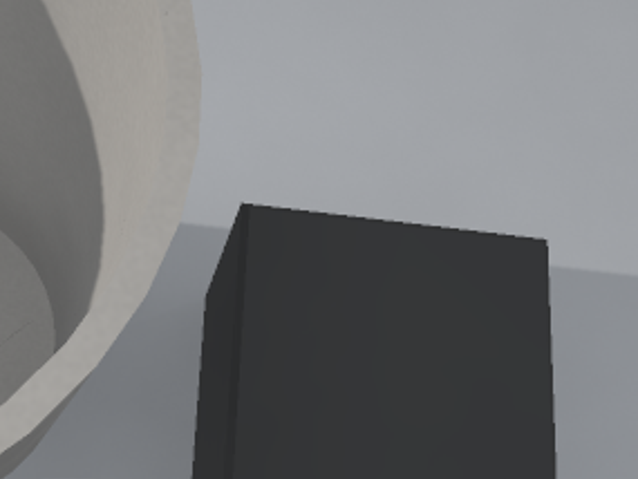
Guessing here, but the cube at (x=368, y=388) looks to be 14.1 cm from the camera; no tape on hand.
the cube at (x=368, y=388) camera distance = 12.8 cm.
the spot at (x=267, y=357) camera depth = 12.6 cm.
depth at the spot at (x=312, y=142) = 19.1 cm.
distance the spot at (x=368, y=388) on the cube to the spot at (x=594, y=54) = 11.6 cm.
